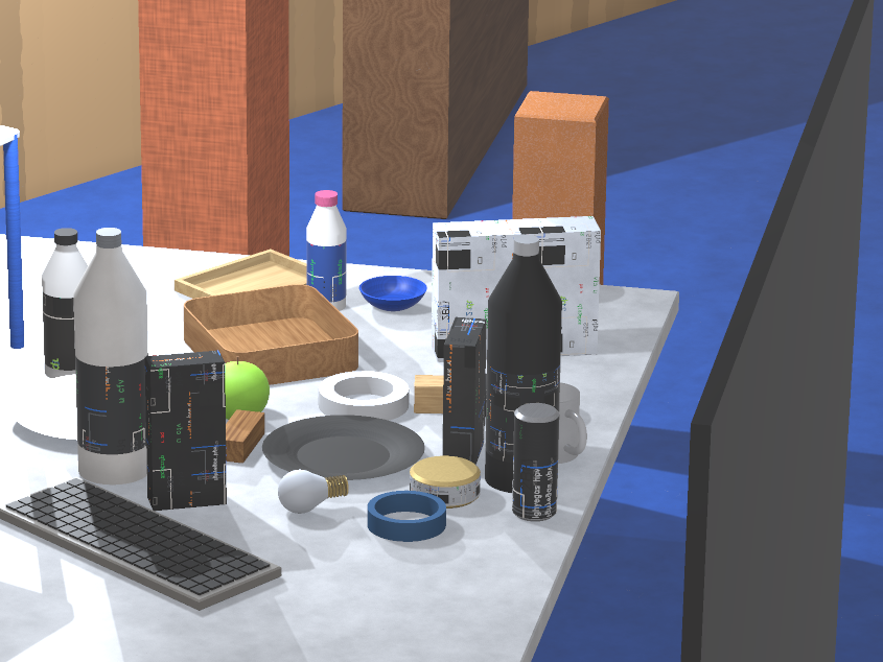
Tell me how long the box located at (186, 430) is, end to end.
around 0.19 m
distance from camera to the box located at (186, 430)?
4.65 m from the camera.
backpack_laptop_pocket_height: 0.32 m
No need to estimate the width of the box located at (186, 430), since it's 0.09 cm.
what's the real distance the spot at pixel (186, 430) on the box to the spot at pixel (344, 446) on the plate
Around 0.28 m.
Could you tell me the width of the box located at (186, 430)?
I think there's been a mix-up: it looks like 0.09 m, not 0.09 cm.
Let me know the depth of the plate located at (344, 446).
About 4.85 m from the camera.
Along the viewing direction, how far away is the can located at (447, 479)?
4.68 m.
